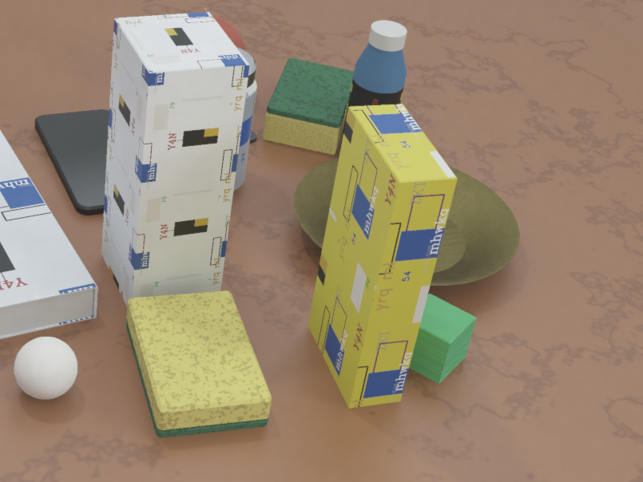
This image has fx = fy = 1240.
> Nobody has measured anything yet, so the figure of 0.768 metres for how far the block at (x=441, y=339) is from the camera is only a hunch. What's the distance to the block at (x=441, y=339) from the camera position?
Around 0.842 metres.
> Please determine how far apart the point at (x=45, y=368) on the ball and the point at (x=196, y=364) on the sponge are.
Around 0.097 metres.
